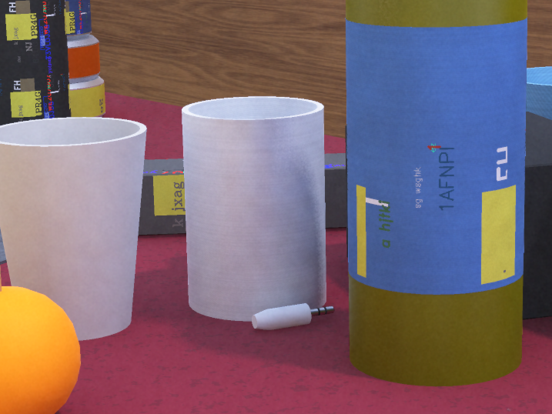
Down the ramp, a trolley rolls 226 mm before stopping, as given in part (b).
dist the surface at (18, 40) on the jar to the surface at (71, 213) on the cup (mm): 441
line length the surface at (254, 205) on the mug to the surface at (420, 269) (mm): 117
